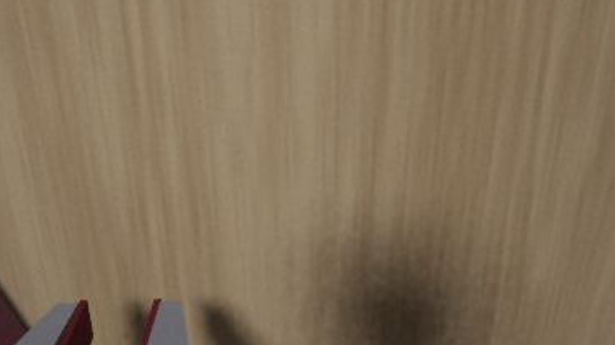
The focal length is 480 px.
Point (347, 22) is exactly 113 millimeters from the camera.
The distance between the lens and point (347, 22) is 113 millimeters.
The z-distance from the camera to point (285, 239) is 135 millimeters.
